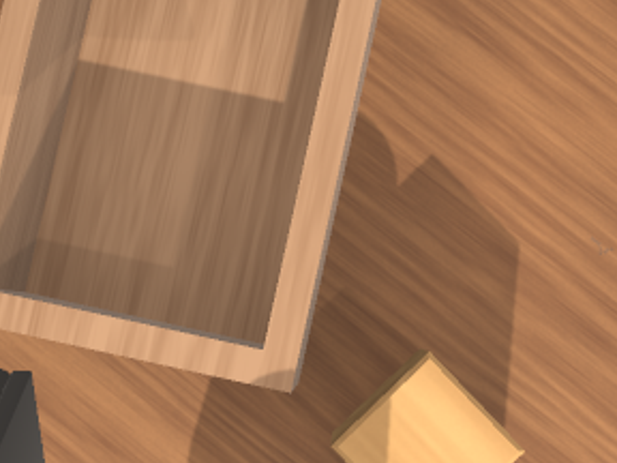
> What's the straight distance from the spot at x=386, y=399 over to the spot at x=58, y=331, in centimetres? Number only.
6.4
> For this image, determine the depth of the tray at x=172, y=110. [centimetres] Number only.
23
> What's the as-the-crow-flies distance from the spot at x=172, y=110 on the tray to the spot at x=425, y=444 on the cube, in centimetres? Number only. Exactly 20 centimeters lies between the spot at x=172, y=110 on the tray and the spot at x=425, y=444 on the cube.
20
